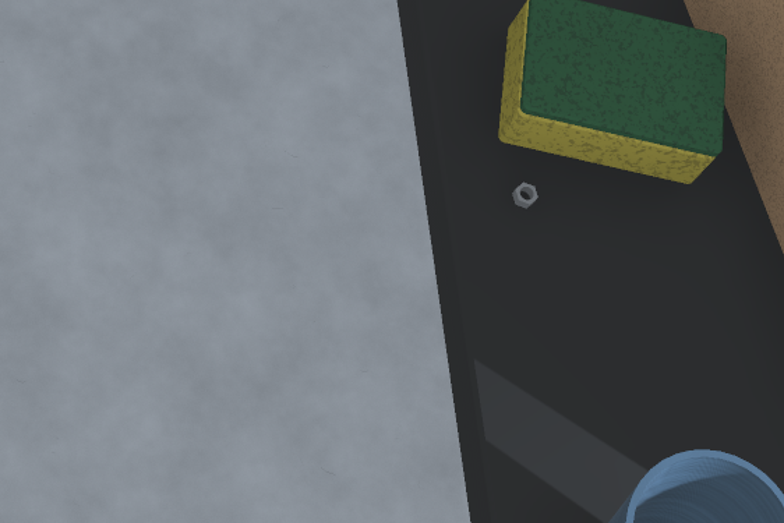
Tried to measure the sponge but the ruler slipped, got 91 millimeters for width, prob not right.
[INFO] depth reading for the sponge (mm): 1042
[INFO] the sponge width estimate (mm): 71
